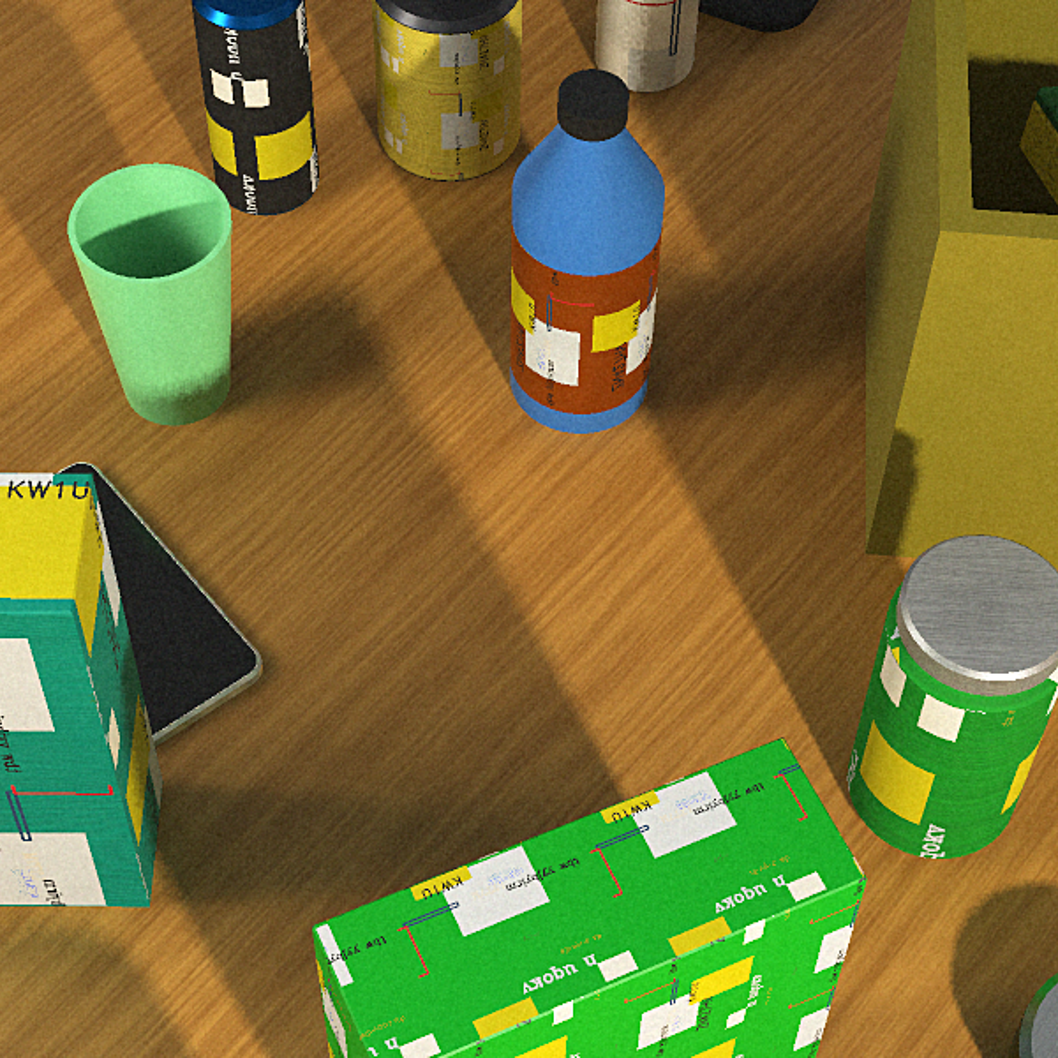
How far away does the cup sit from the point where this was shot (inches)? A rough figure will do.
41 inches
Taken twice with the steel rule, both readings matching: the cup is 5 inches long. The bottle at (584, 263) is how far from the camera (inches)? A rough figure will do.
41 inches
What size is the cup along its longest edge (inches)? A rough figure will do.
5 inches
